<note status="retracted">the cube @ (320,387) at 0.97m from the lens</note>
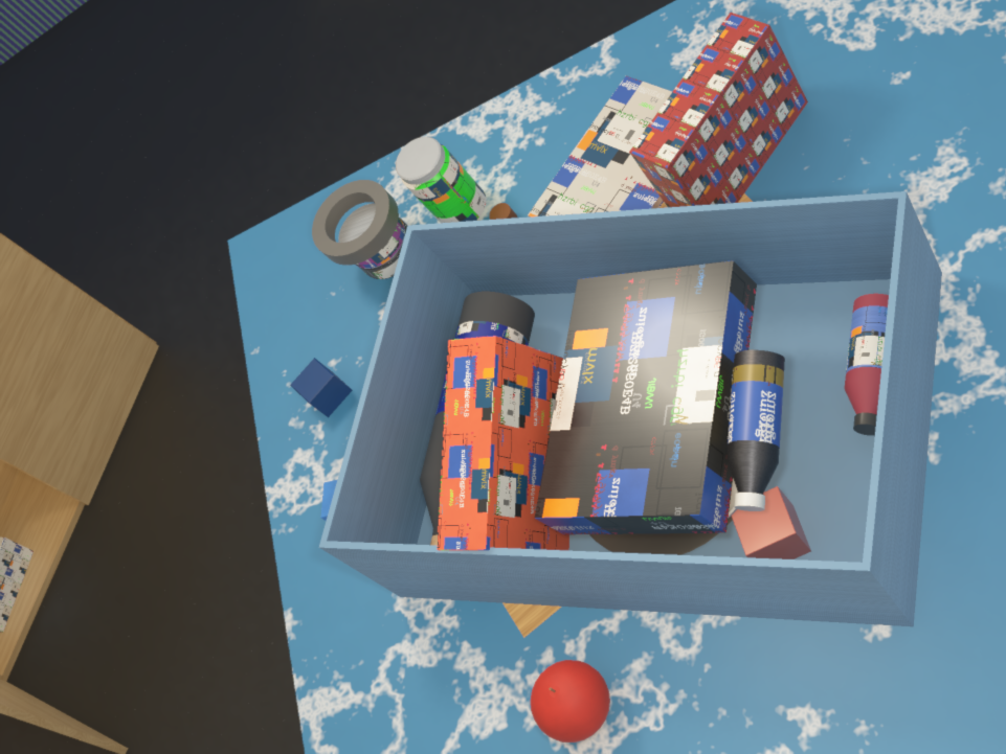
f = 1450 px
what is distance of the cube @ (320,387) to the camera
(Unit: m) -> 1.82m.
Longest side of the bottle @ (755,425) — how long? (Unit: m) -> Approximately 0.16m.
